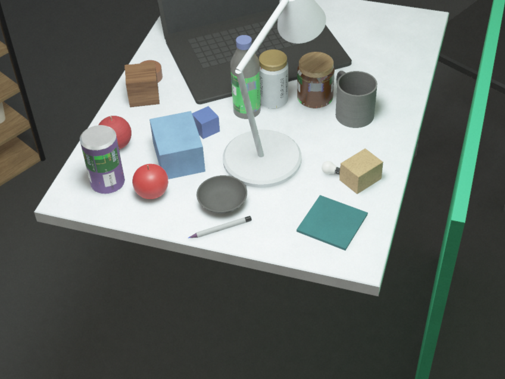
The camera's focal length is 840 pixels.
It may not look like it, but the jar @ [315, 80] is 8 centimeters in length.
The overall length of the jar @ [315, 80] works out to 8 centimeters.
